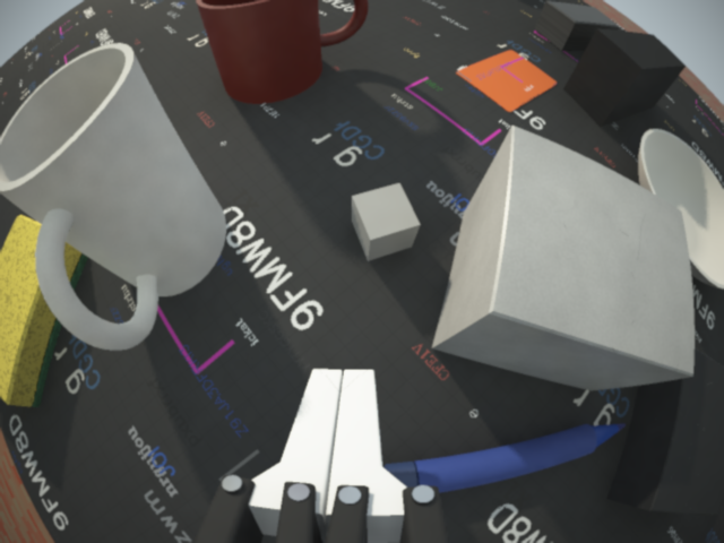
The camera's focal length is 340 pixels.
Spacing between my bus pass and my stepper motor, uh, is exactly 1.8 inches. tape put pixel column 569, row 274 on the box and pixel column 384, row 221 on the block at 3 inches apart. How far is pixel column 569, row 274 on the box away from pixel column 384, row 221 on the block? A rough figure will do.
3 inches

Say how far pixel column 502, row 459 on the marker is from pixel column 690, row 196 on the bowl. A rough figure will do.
10 inches

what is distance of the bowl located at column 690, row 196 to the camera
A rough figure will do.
7 inches

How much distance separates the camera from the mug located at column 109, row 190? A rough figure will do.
3 inches

